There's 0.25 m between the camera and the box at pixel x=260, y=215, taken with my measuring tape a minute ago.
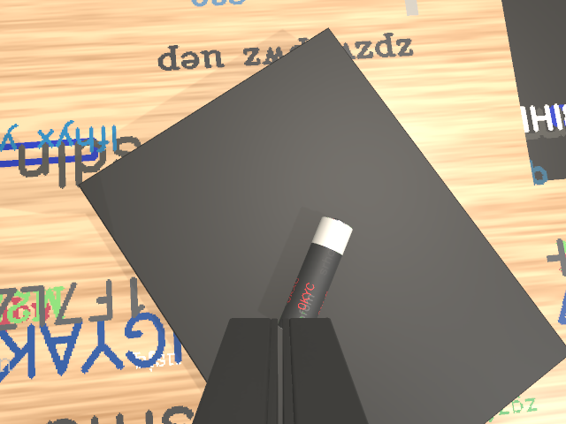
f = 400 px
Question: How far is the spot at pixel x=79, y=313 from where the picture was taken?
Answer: 0.27 m.

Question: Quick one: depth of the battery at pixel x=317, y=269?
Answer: 0.23 m.

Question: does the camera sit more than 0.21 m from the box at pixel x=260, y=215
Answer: Yes.

